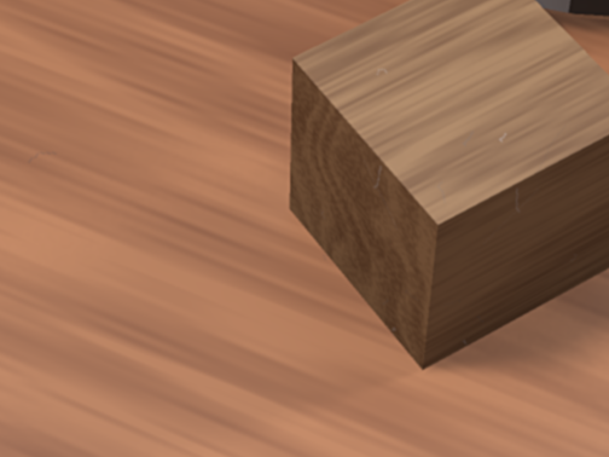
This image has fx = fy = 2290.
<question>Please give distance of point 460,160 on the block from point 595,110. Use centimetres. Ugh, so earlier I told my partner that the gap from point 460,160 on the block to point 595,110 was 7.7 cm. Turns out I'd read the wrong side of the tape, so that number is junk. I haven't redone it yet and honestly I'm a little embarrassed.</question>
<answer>2.3</answer>
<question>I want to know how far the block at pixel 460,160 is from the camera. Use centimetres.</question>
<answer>34.9</answer>
